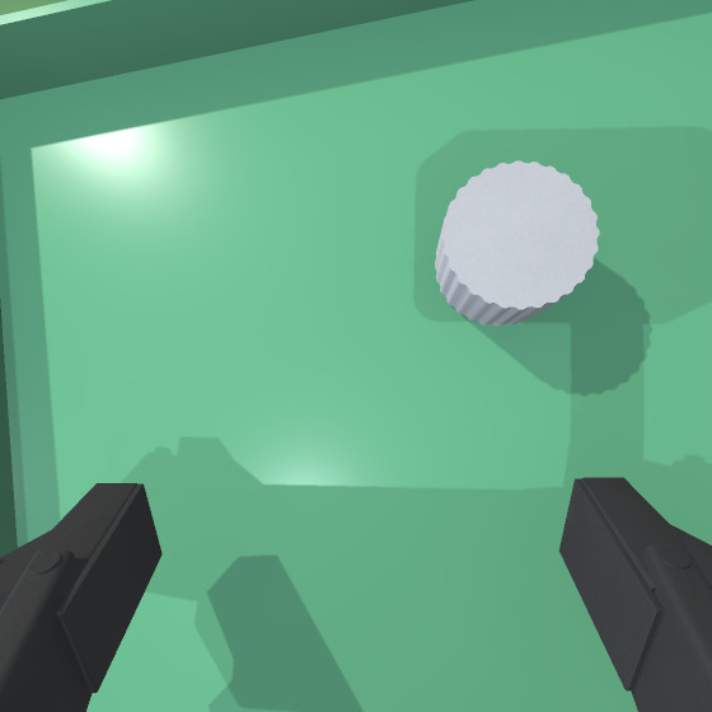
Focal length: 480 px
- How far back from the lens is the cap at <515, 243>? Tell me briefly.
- The depth is 10.7 cm.
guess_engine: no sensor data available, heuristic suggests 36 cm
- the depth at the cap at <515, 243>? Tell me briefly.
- I'd estimate 10.7 cm.
